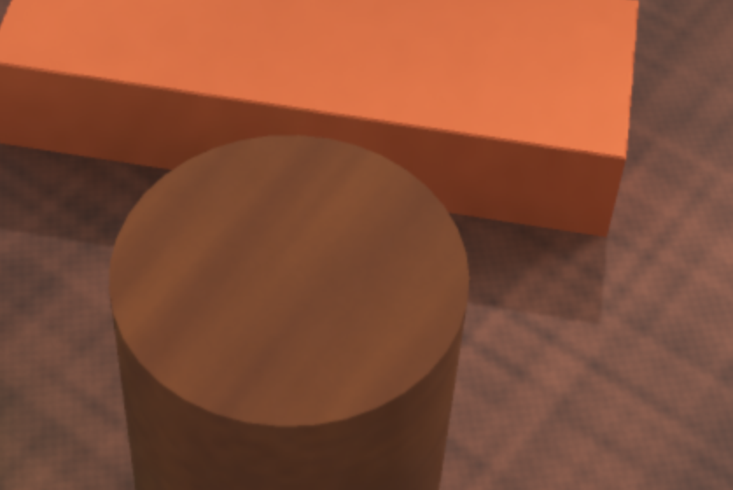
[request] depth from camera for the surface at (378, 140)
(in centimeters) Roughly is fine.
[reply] 32 cm.
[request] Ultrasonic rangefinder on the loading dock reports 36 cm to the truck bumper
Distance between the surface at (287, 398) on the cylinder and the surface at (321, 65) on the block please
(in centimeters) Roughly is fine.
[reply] 12 cm.
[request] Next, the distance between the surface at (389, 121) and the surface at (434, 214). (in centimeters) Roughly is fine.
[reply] 9 cm.
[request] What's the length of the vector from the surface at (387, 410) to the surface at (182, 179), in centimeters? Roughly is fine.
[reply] 5 cm.
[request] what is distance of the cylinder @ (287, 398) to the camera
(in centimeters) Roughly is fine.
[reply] 21 cm.
